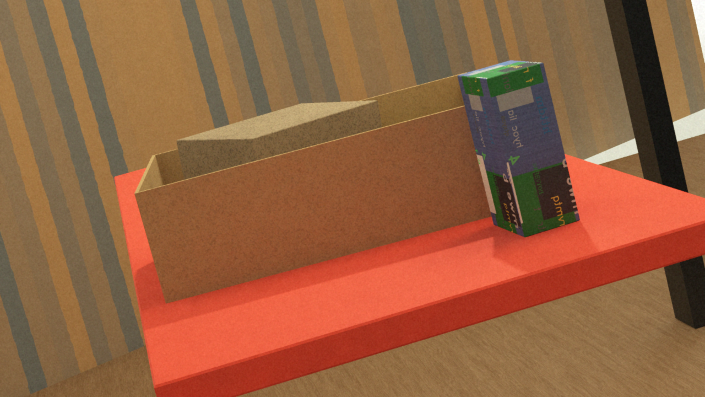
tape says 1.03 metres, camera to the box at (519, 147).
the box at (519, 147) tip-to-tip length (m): 0.12
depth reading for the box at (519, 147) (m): 1.03
